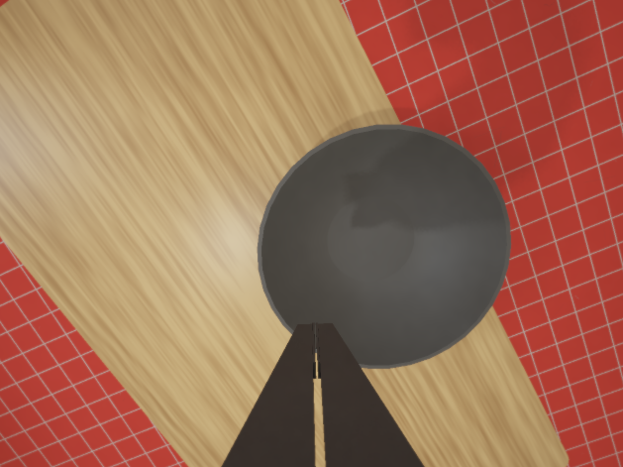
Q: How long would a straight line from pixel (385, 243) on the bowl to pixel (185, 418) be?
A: 0.259 m
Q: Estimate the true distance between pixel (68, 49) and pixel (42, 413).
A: 0.336 m
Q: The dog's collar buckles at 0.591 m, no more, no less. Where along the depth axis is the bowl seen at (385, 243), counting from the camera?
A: 0.277 m
